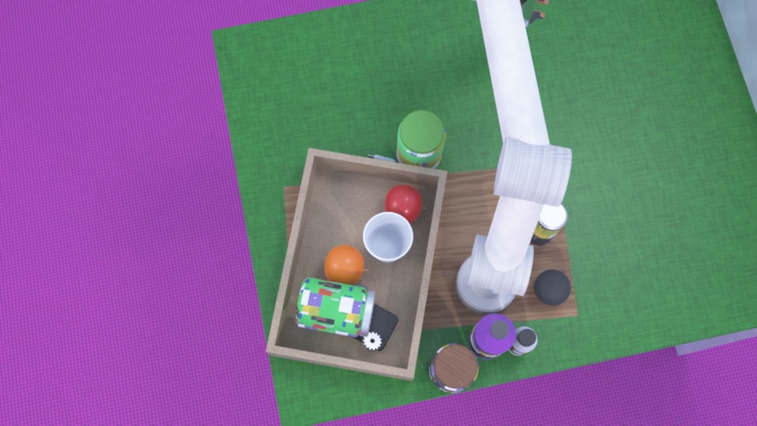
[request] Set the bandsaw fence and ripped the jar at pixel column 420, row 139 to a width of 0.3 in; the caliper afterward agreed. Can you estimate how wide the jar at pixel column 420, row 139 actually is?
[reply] I think there's been a mix-up: it looks like 0.3 feet, not 0.3 in.
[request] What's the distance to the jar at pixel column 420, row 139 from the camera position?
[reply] 4.8 feet.
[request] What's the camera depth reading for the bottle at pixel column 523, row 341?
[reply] 4.6 feet.
